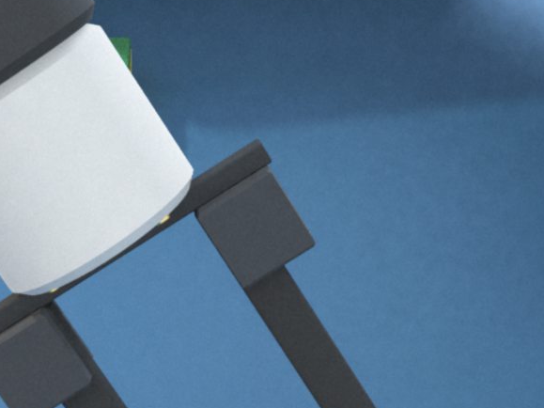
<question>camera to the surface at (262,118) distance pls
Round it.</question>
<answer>about 79 cm</answer>
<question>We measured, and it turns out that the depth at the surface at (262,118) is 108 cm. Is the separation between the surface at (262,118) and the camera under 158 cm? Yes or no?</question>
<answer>yes</answer>
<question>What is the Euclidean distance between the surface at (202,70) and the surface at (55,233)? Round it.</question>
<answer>about 70 cm</answer>
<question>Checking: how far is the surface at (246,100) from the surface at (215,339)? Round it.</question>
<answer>about 28 cm</answer>
